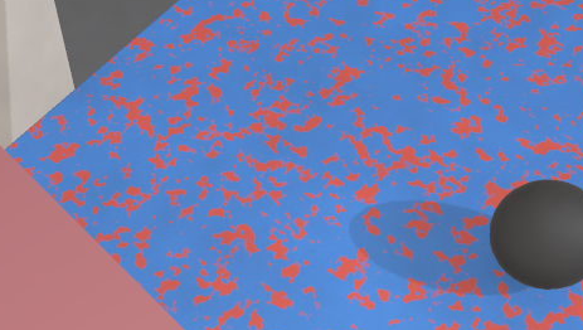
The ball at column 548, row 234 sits 314 millimeters from the camera.
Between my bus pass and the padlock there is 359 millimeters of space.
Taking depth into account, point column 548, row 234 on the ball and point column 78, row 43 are 1225 millimeters apart.
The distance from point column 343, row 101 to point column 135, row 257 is 130 millimeters.
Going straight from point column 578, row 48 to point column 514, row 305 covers 158 millimeters.
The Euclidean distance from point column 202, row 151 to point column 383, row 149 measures 83 millimeters.
